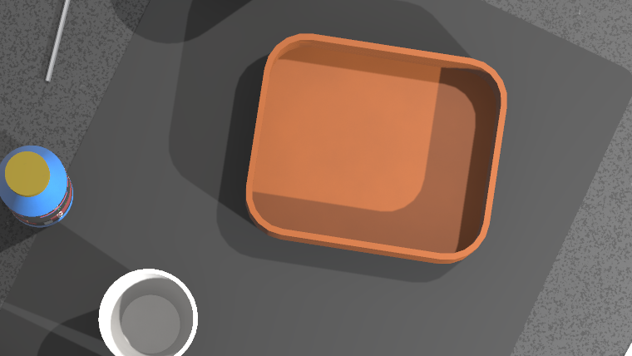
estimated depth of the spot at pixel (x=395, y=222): 2.2m
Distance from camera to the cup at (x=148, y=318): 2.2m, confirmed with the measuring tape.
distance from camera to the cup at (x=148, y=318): 2.2m
